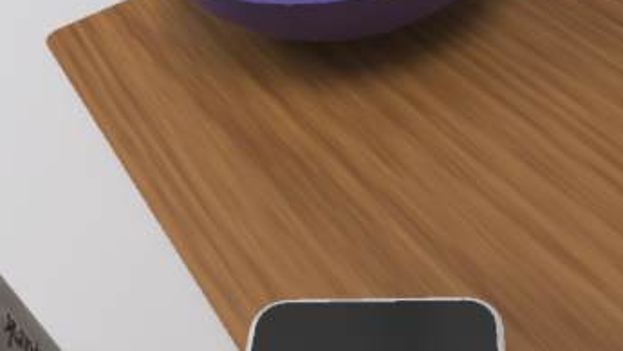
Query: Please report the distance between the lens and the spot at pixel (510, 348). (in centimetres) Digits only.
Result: 21.1
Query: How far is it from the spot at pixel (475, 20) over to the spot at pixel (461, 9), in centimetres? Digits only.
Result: 1.1
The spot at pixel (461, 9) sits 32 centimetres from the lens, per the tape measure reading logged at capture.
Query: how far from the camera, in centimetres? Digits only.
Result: 32
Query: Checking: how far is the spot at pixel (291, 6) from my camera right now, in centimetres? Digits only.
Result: 26.7
